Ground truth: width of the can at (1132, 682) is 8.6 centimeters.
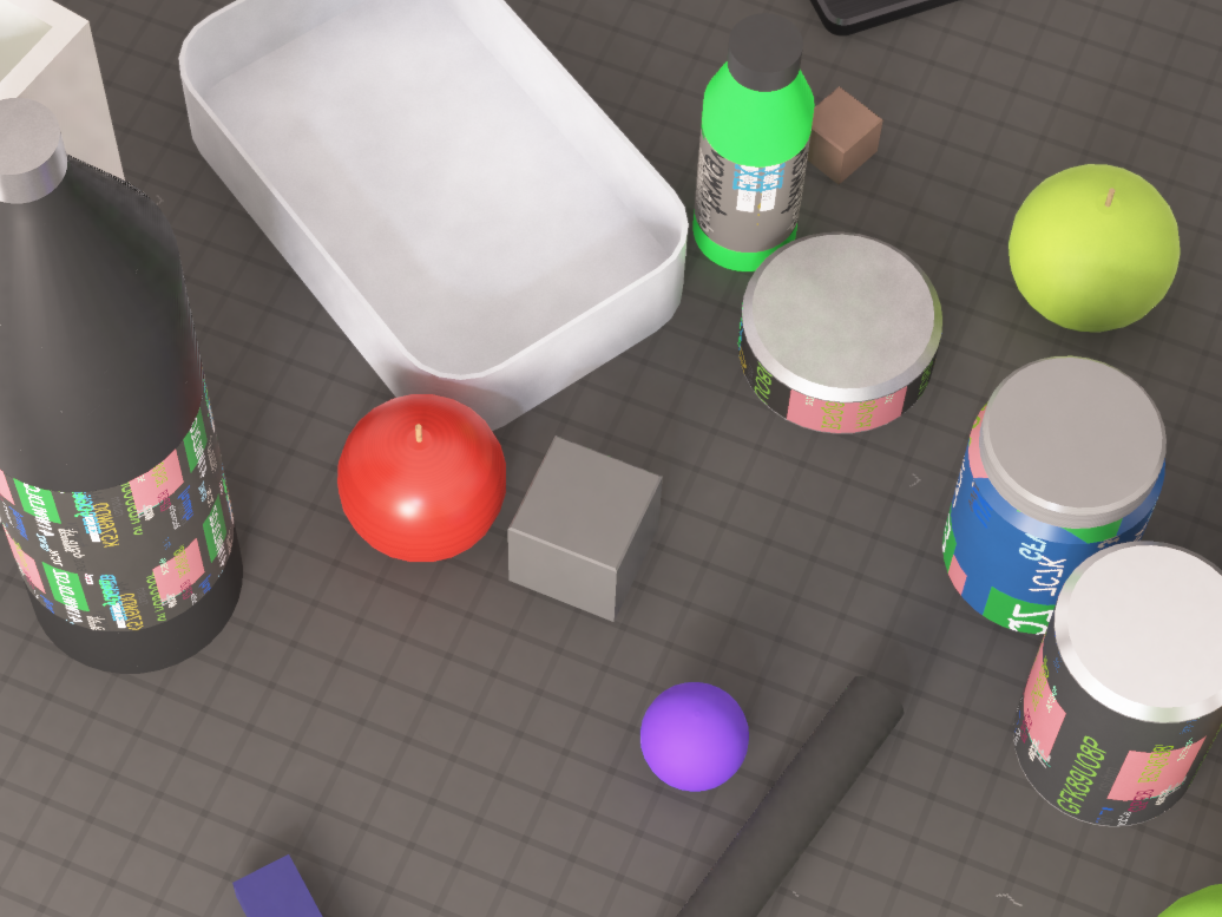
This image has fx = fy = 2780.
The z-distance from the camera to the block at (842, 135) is 148.4 centimeters.
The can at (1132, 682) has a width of 8.6 centimeters.
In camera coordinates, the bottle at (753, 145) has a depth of 138 centimeters.
